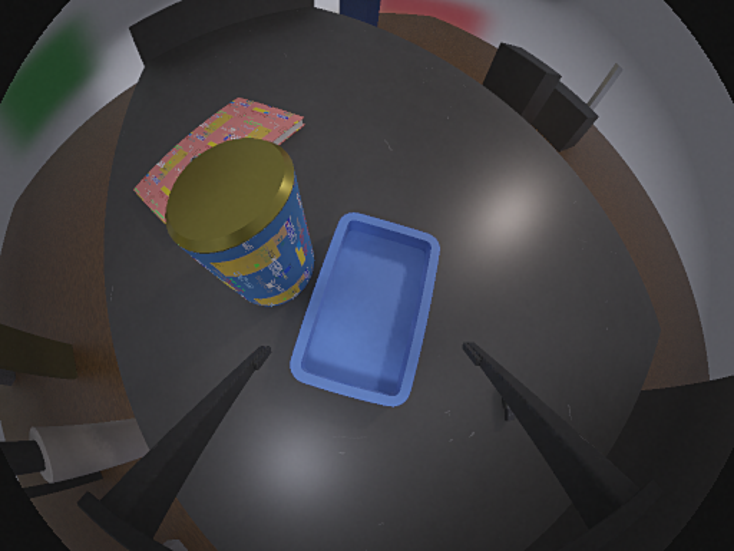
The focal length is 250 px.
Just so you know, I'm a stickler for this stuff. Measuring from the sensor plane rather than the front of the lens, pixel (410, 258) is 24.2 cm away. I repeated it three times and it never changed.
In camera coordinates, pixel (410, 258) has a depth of 24.2 cm.
